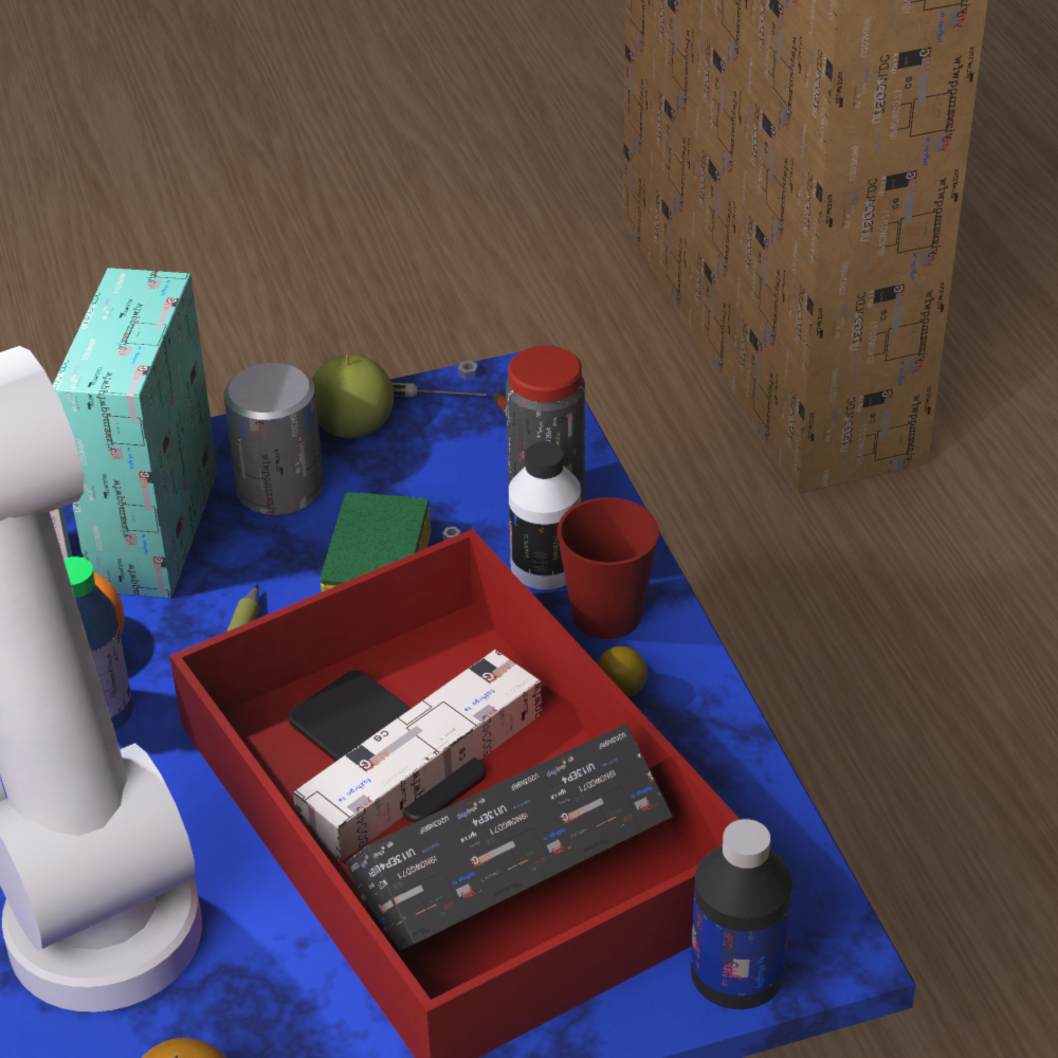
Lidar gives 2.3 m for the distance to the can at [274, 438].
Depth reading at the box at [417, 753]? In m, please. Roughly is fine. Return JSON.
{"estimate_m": 2.1}

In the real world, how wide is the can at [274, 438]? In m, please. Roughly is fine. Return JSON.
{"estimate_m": 0.1}

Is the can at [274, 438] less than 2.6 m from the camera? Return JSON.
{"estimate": true}

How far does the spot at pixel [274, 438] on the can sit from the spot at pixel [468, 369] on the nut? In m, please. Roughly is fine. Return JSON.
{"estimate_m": 0.3}

